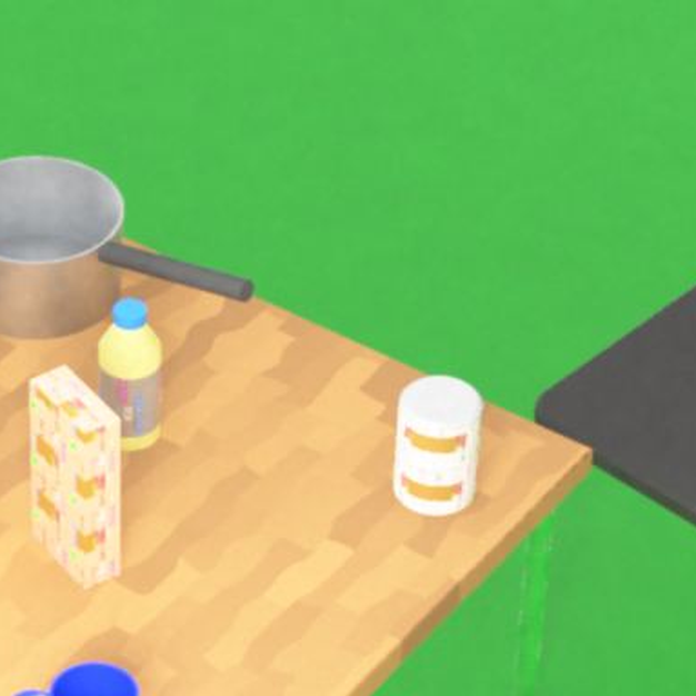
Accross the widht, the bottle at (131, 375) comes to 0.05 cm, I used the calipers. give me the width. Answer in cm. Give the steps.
0.05 cm can't be right, so I'll go by the picture.
Distance from the camera ≈ 353.7 cm
Opposite edges: (99, 375), (159, 375)
Span in pixels = 159 - 99 = 60 px
Focal length ≈ 3870 px
Actual span = distance from the camera · span in pixels / focal length = 353.7 · 60 / 3870 = 5.5 cm
